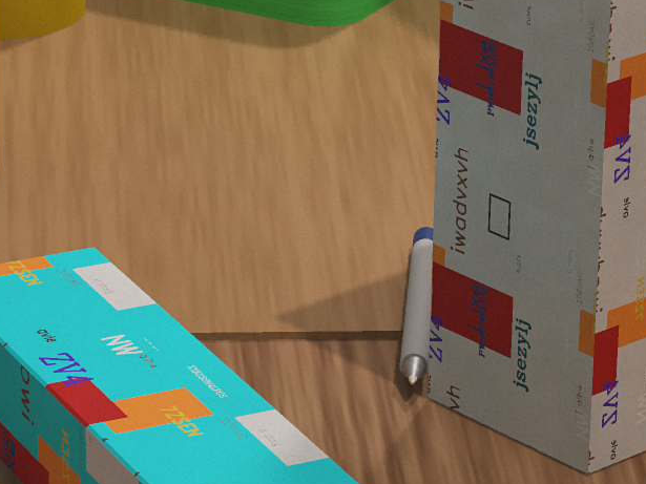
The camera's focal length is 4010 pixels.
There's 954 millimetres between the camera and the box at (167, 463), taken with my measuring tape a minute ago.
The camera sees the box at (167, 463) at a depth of 954 millimetres.
